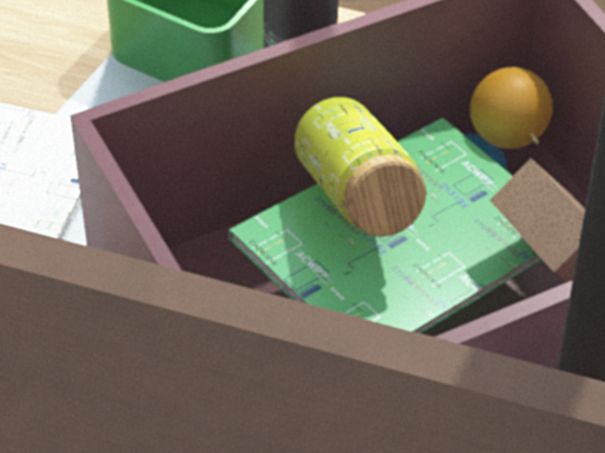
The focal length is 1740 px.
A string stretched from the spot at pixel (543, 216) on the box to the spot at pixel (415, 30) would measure 0.2 m.
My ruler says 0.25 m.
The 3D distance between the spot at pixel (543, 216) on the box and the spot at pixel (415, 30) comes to 0.25 m.
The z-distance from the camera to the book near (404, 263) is 1.6 m.
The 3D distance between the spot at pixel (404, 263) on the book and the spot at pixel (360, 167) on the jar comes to 0.13 m.
